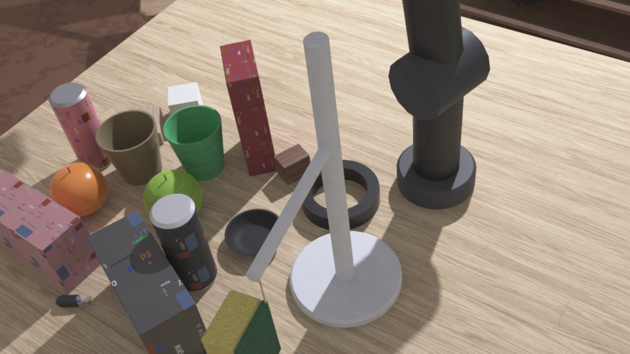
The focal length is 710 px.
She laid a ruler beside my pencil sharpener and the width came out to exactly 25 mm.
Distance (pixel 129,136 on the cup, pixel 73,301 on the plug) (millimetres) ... 267
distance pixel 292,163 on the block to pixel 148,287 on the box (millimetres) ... 285
